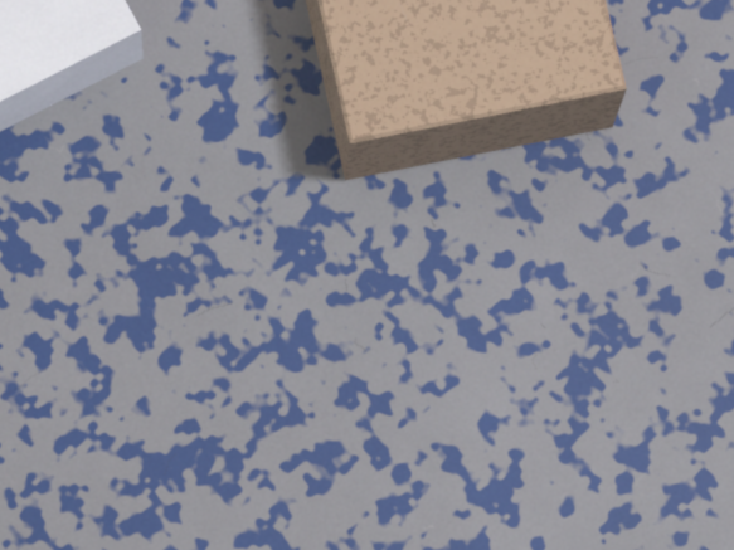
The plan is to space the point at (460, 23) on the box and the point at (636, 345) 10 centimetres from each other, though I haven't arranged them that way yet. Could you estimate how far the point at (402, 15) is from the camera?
Approximately 91.3 centimetres.
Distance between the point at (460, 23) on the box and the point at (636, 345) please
I'd say 8.9 centimetres.
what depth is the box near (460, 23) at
Maybe 91.3 centimetres.
